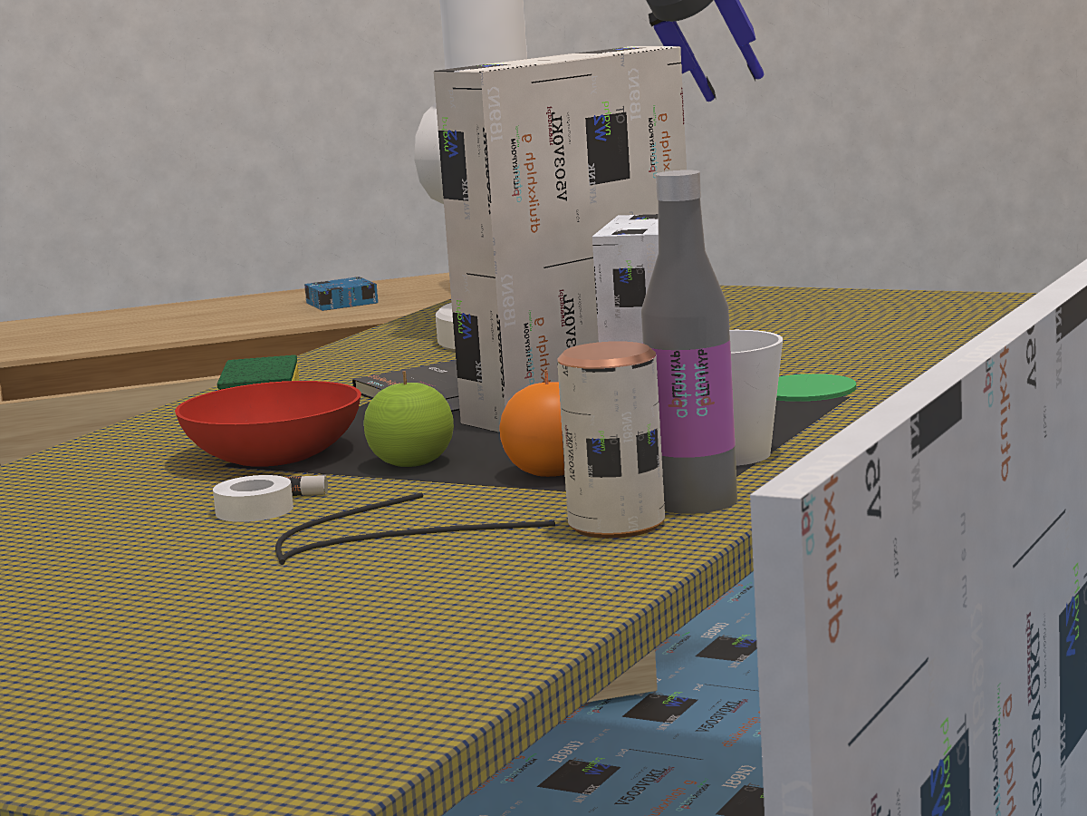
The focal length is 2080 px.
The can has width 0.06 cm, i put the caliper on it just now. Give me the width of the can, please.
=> It looks closer to 0.06m, so I'd double-check that 0.06 cm.
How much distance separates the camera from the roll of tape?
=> Roughly 1.48m.
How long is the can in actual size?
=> Roughly 0.13m.
